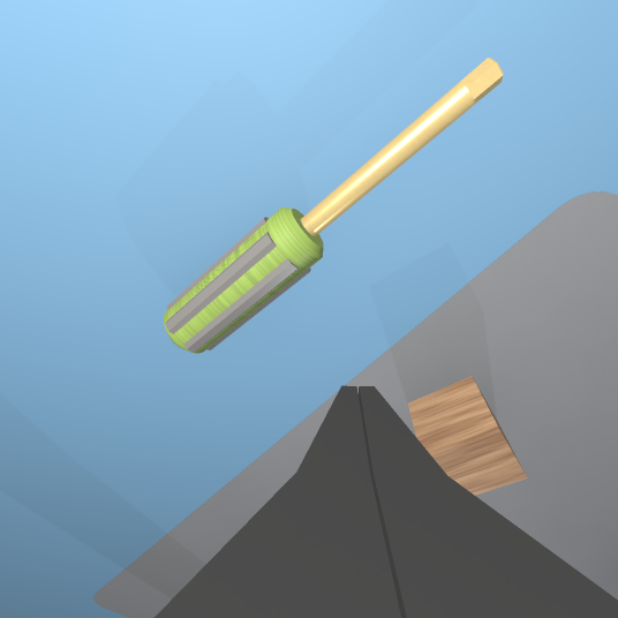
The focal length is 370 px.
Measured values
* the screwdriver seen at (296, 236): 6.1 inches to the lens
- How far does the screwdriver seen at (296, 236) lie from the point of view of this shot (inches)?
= 6.1
